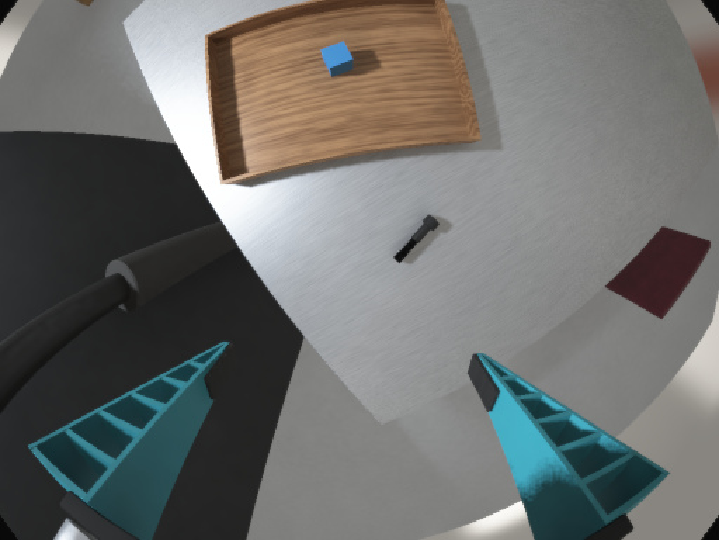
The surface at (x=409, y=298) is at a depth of 34.5 cm.
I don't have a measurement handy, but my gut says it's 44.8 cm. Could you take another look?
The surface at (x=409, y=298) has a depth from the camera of 34.5 cm.
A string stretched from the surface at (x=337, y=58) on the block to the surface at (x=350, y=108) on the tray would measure 6.3 cm.
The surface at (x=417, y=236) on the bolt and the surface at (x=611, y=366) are 266.1 cm apart.
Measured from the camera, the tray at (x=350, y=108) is 27.1 cm away.
